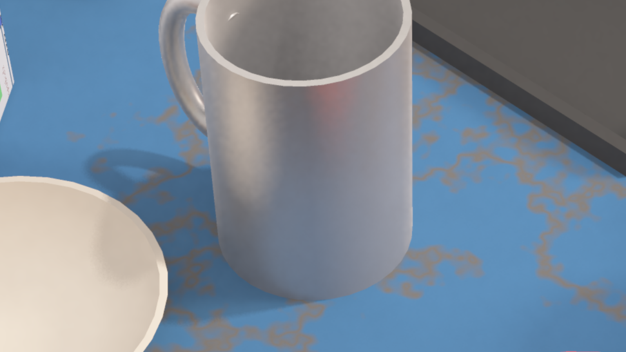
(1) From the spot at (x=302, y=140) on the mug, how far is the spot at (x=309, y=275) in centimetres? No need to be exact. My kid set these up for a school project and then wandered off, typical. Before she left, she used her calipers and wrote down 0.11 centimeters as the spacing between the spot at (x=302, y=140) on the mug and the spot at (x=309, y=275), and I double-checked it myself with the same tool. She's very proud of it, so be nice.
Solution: It looks closer to 7 centimeters, so I'd double-check that 0.11 centimeters.
